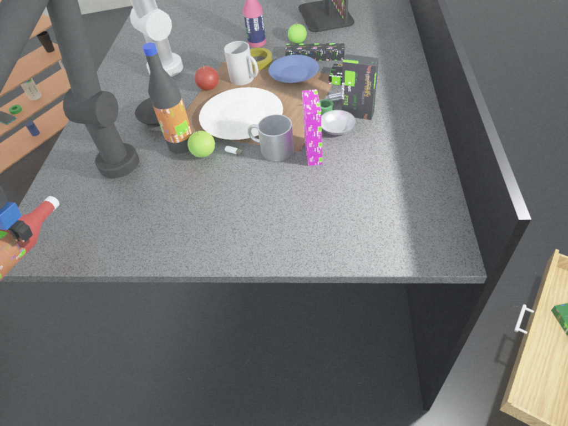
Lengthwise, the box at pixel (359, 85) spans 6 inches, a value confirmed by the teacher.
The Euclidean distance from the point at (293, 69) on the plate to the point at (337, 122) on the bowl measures 11 inches.
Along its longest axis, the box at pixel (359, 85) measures 6 inches.
